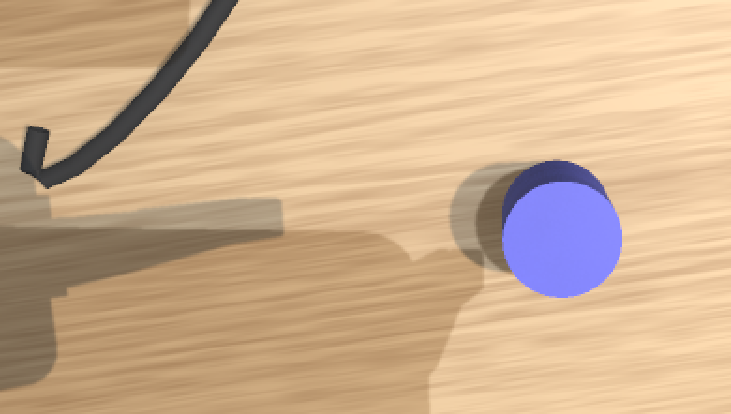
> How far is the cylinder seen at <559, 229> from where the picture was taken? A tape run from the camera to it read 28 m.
About 28 cm, going by the photo. Is 28 m a typo?
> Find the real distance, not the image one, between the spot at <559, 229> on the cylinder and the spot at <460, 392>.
7.5 cm
